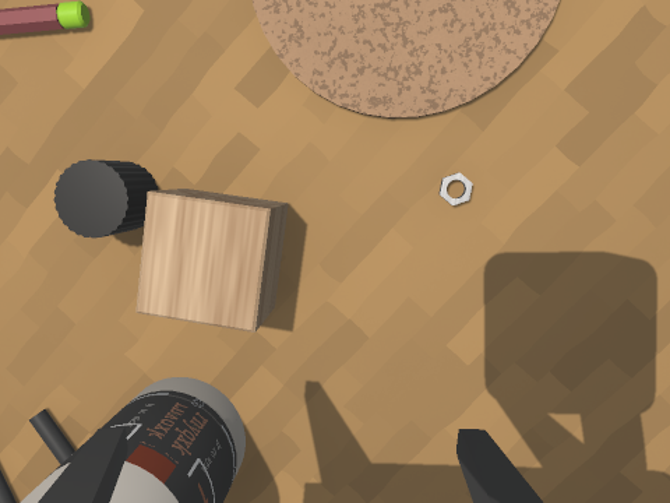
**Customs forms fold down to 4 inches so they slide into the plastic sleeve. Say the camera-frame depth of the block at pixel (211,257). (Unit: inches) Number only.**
7

